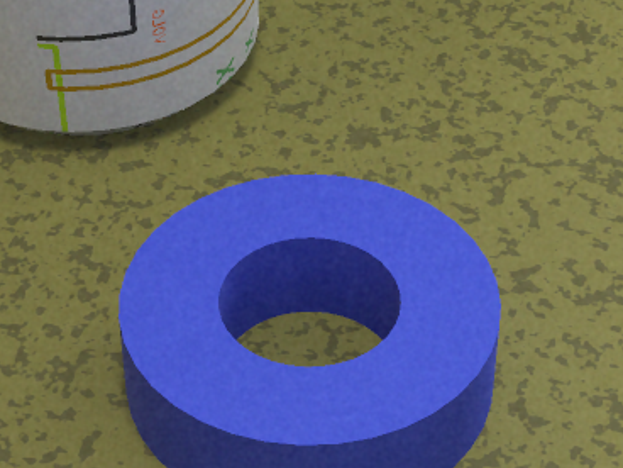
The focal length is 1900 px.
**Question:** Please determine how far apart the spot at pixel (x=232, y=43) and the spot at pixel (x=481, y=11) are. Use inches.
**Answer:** roughly 2.5 inches

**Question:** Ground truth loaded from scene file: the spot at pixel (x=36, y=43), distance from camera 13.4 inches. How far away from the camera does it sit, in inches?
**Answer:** That's 13.4 inches.

